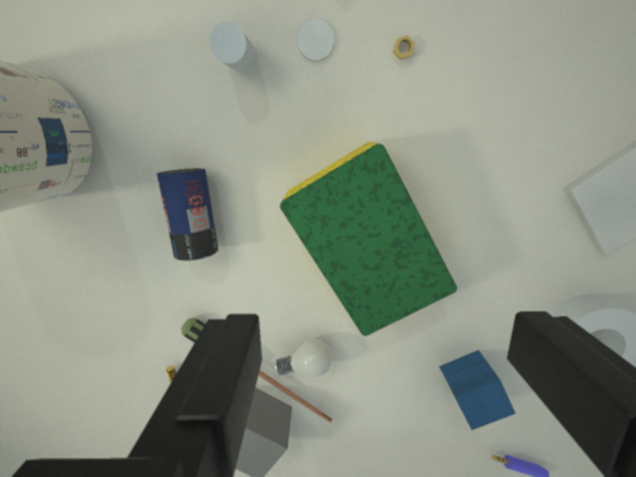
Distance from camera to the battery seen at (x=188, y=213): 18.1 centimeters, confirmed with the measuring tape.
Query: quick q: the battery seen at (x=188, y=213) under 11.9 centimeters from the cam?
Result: No
